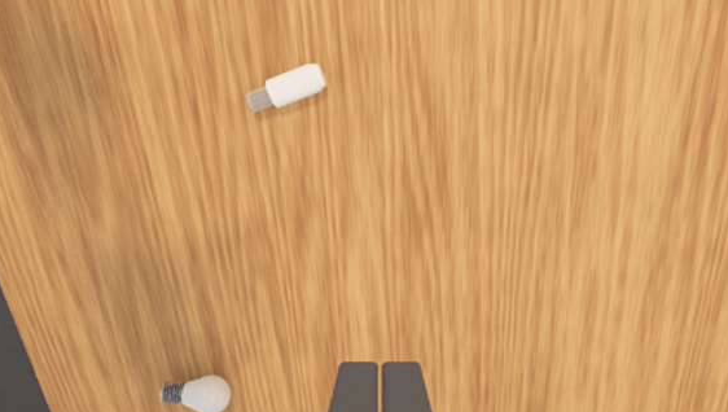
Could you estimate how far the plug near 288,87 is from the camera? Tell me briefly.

14.1 in from the camera.

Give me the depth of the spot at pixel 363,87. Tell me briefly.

Estimated at 14.5 in.

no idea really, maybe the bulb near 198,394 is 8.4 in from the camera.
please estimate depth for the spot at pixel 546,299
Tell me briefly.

16.6 in.

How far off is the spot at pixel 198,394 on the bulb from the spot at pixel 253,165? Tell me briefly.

Looks like 7.2 in.

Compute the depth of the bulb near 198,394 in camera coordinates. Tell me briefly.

That's 17.2 in.

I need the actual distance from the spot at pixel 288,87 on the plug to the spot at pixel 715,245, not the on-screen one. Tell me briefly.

Straight line: 12.1 in.

